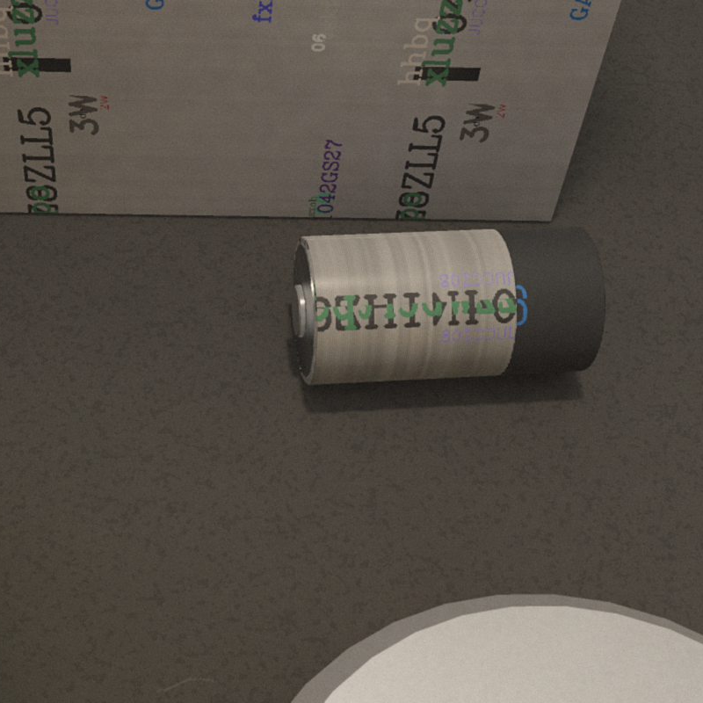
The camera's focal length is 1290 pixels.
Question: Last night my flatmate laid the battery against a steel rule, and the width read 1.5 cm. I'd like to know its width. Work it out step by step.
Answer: Actual size = 1.5 cm (from the question)
No estimate is needed, so the answer is 1.5 cm.
